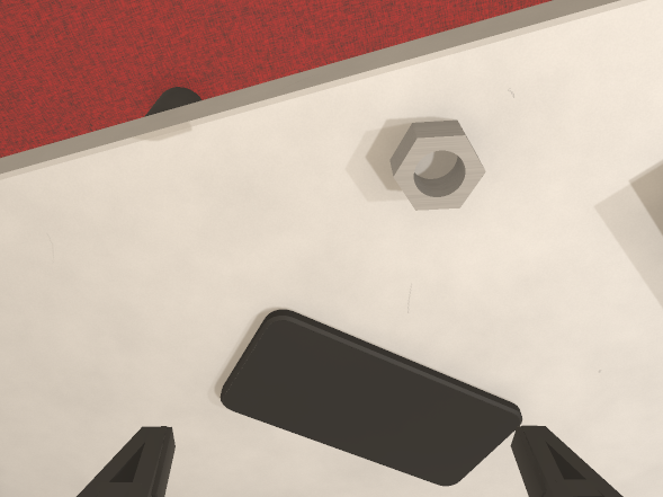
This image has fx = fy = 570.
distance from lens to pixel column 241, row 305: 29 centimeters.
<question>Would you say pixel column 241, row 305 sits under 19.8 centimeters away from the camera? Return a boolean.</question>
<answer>false</answer>
